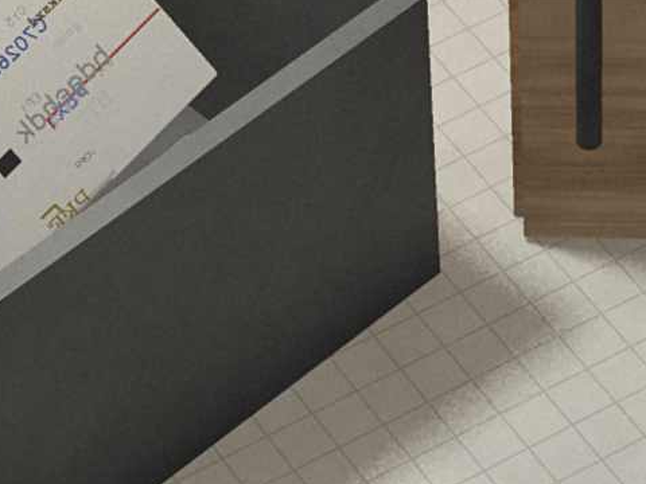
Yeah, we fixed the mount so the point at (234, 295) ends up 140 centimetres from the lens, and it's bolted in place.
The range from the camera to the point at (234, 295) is 140 centimetres.
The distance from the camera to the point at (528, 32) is 142 centimetres.
